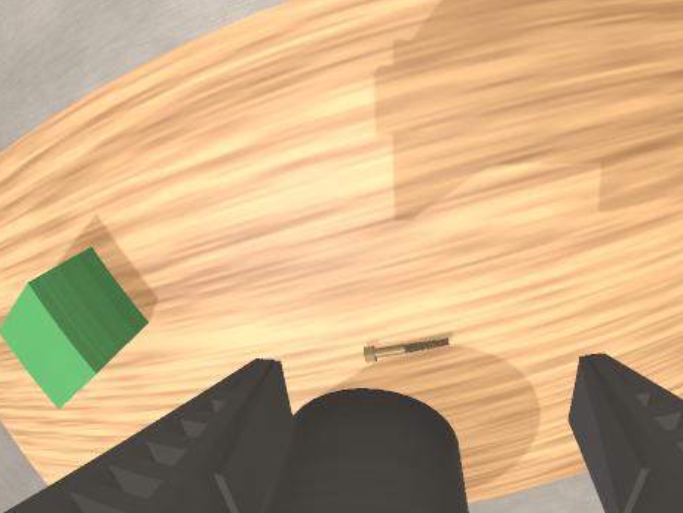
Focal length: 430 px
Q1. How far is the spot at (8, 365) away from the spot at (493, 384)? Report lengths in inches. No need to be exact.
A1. 11 in

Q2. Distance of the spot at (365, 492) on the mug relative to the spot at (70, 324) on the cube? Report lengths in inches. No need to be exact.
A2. 5 in

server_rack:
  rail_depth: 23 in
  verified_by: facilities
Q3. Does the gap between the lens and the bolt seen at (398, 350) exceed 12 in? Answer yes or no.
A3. No

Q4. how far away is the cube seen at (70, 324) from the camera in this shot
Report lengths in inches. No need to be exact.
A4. 6 in

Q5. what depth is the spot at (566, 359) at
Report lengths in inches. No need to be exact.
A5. 6 in

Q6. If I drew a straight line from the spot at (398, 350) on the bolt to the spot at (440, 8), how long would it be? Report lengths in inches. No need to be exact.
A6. 5 in

